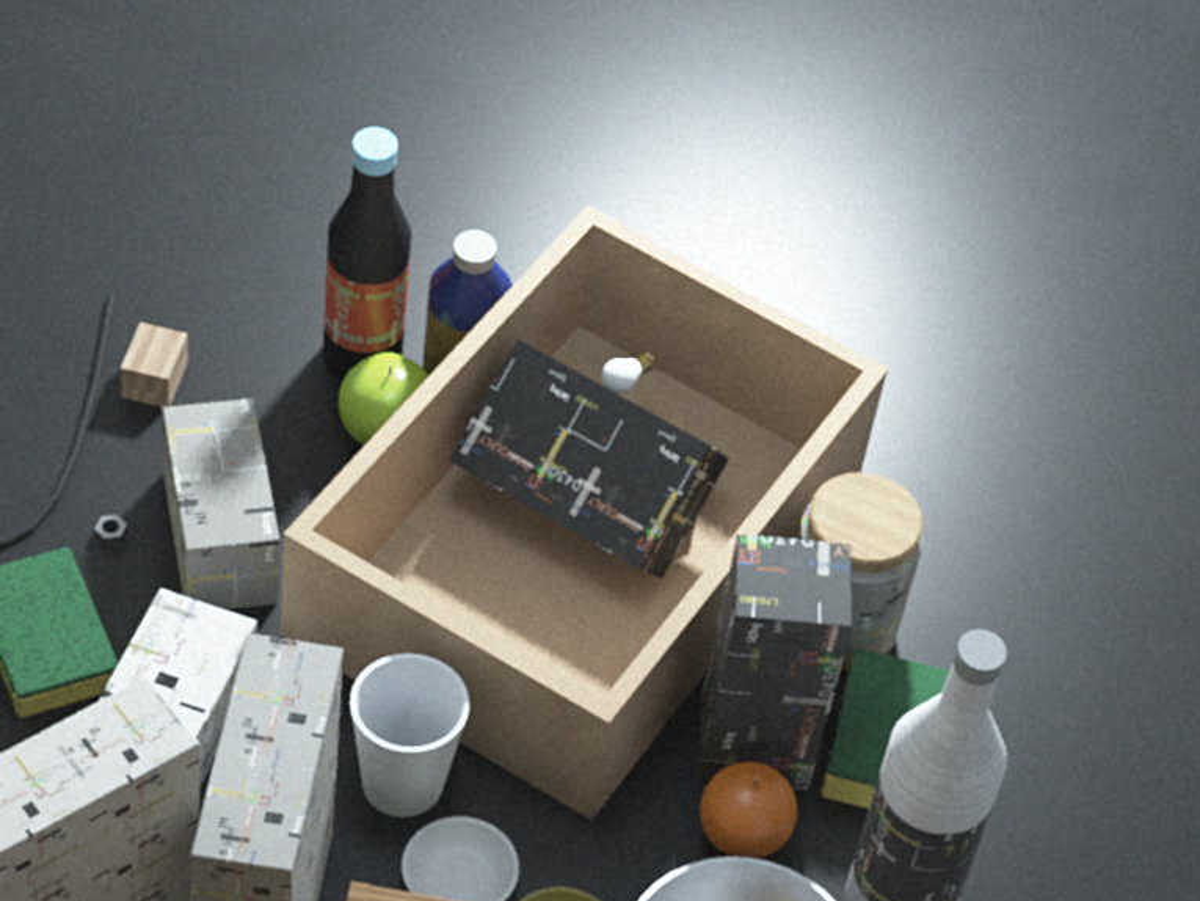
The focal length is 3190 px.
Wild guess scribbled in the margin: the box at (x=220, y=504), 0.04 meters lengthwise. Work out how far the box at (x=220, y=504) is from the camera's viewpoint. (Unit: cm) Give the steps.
Real span ~ 14.6 cm
Endpoints: (204, 404), (237, 607)
Span in the image = sqrt((237 - 204)**2 + (607 - 404)**2) = 206 px
Distance from the camera = focal length * real span / span in the image = 3190 * 14.6 / 206 = 226.1 cm
